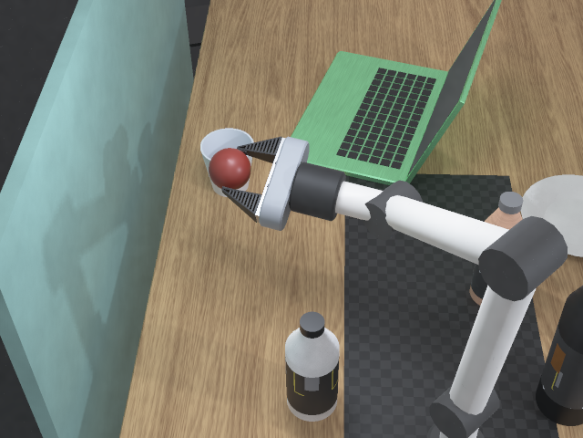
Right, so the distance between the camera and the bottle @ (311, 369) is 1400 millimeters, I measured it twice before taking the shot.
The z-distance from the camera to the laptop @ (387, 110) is 2079 millimeters.
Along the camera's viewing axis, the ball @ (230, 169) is 1508 millimeters out.
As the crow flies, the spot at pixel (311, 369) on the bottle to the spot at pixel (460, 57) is 993 millimeters.
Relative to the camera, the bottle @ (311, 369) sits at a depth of 1400 millimeters.
